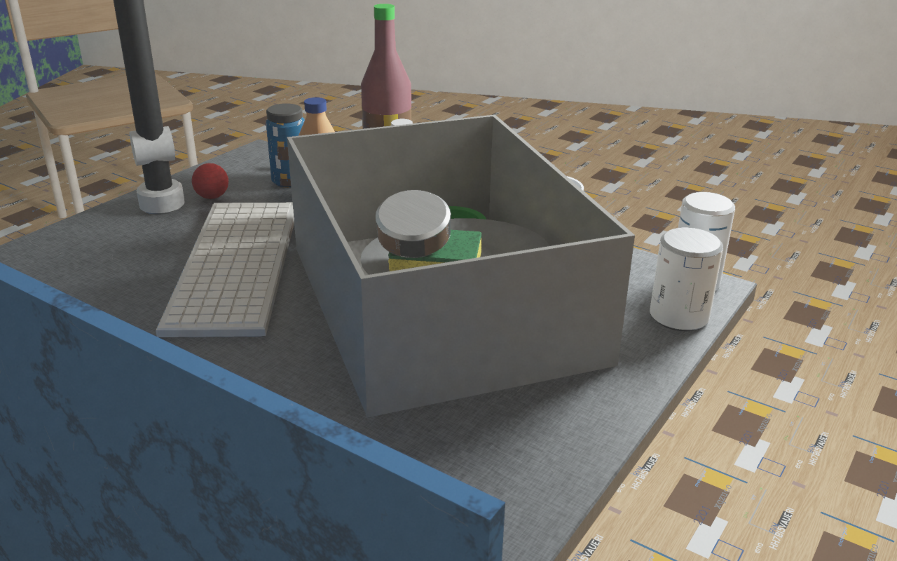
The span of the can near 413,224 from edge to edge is 8.2cm.
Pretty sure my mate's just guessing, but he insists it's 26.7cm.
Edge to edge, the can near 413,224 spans 8.2cm.
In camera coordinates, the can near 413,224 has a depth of 98cm.
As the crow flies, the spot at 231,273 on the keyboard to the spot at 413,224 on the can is 31.2cm.
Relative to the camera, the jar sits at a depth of 139.2cm.
